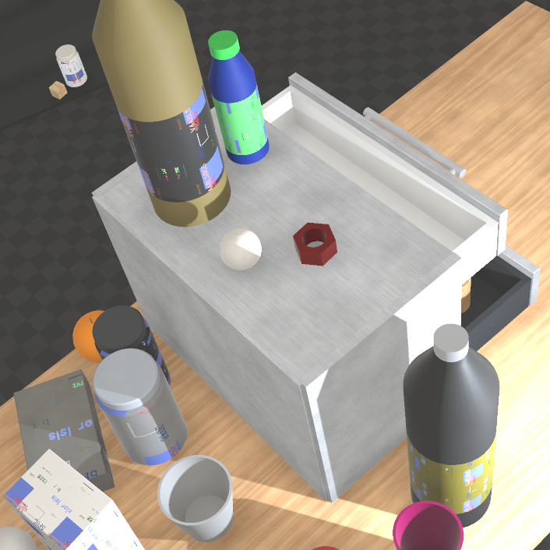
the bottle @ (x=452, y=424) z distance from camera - 88 cm.
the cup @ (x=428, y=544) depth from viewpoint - 103.7 cm.
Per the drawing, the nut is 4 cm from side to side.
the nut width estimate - 4 cm.
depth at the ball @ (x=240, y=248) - 96.5 cm.
